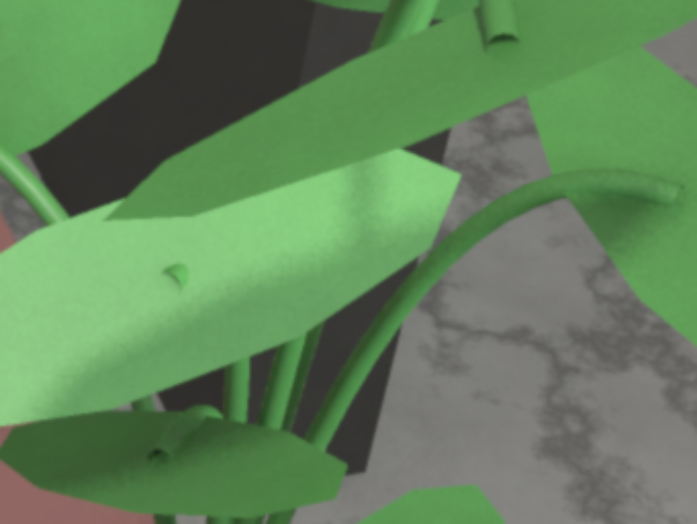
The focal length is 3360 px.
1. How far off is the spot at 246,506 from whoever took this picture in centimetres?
46.7
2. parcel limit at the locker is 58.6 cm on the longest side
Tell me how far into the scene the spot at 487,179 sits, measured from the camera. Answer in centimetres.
200.3
